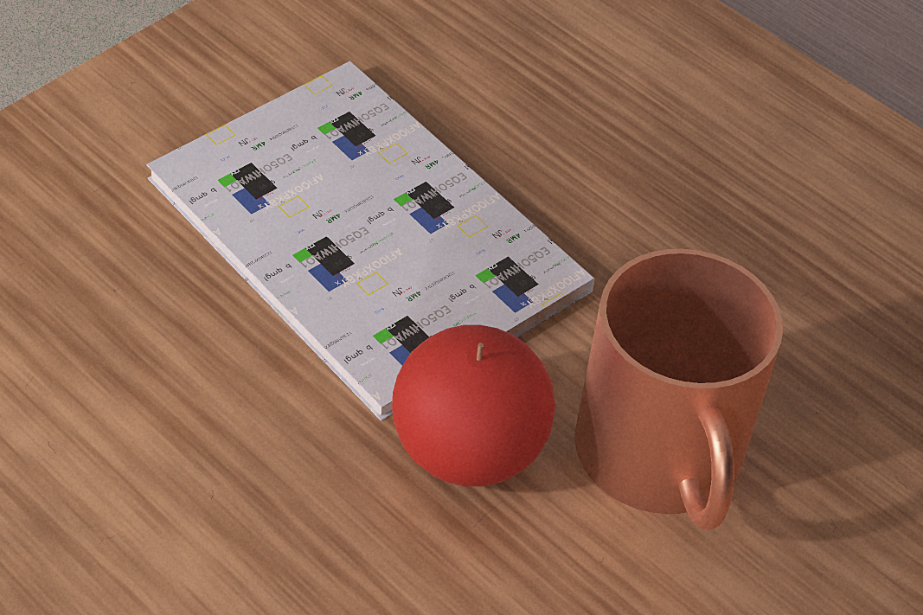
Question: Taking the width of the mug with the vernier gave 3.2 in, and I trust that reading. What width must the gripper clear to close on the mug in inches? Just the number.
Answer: 3.2

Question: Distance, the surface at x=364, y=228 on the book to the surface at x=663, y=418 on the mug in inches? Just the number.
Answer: 9

